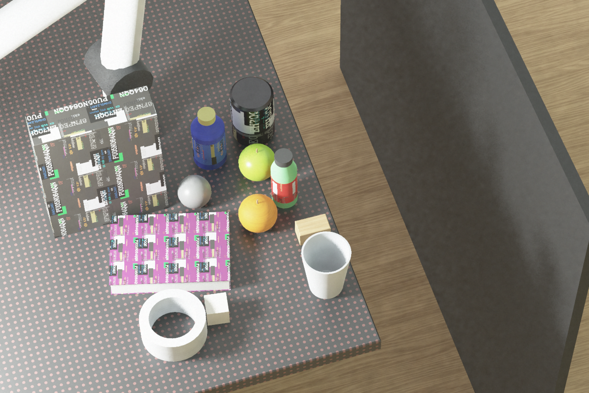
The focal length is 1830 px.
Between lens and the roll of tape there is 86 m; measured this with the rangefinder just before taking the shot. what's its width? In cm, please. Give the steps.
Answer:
86 m can't be right, so I'll go by the picture.
Distance ≈ 290.3 cm
Edges: (140, 329), (205, 321)
Span in pixels = sqrt((205 - 140)^2 + (329 - 321)^2) = 65 px
True span = distance * span in pixels / focal length = 290.3 * 65 / 1830 = 10.3 cm
